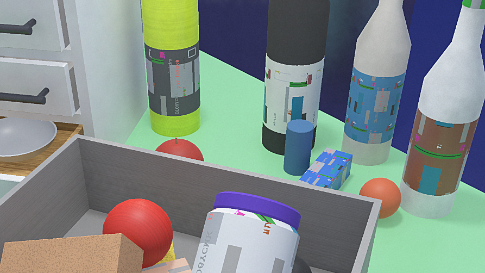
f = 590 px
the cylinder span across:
4 centimeters
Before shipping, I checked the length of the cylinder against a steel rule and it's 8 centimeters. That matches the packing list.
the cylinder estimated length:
8 centimeters
